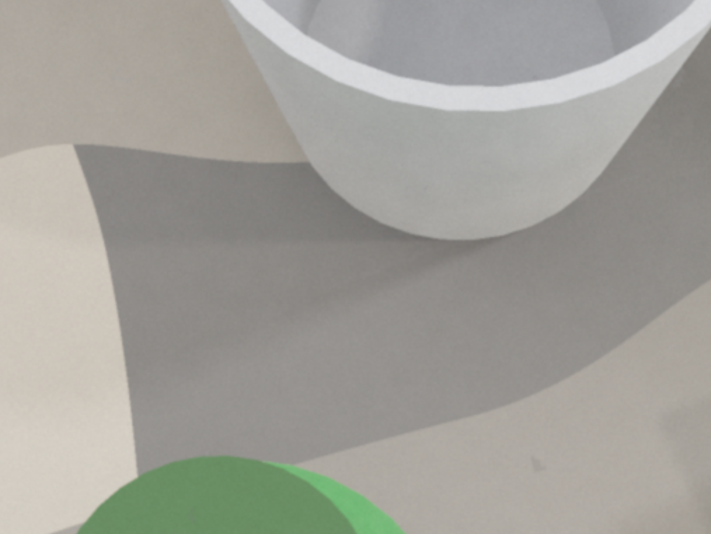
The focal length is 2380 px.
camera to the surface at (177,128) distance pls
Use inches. 14.2 inches
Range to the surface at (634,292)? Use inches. 13.8 inches
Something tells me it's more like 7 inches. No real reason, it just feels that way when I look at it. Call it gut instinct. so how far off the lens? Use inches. 13.8 inches
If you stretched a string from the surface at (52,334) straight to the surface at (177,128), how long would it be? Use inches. 1.4 inches
